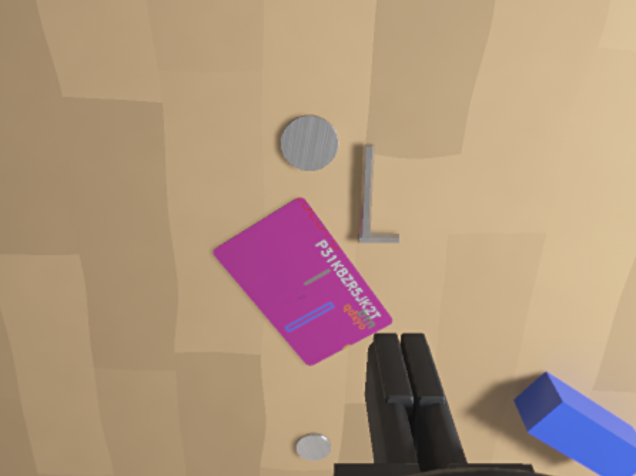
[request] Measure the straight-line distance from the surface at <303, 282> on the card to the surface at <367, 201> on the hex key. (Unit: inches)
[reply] Approximately 2.2 in
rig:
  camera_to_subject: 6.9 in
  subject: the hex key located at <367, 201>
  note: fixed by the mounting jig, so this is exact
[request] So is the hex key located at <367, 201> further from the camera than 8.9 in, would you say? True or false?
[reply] False
